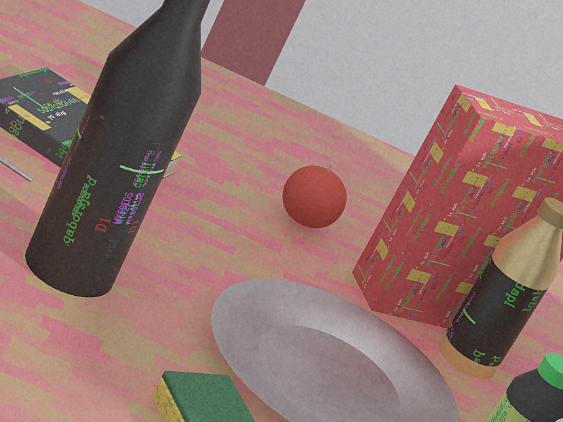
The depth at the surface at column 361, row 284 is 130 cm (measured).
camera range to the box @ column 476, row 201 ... 123.1 cm
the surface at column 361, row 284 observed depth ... 130 cm
